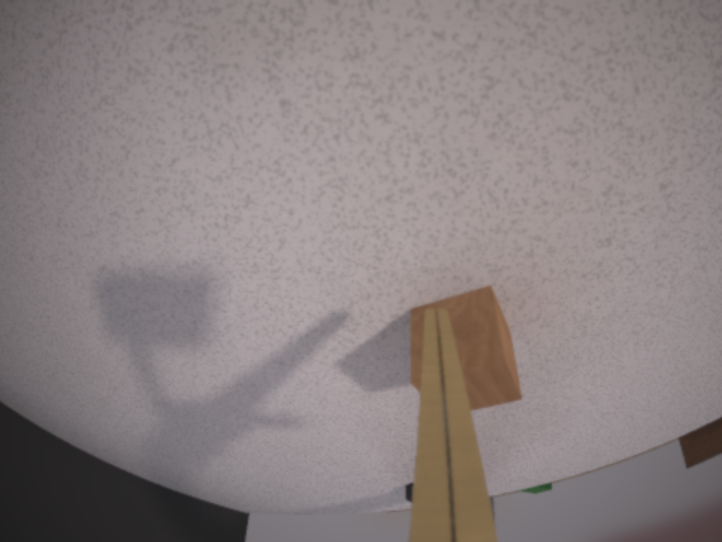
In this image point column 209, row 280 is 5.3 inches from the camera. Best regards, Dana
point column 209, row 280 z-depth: 5.3 inches
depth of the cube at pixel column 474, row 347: 4.3 inches
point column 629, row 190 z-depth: 3.5 inches
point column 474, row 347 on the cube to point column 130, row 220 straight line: 4.9 inches
